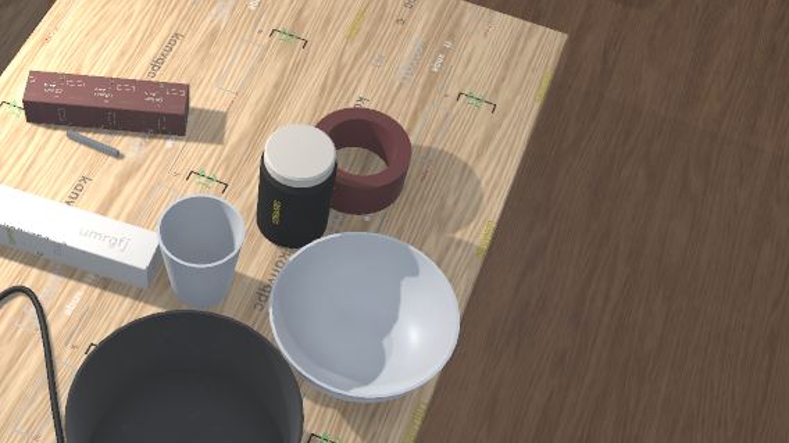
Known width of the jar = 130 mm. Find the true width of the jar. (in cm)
13
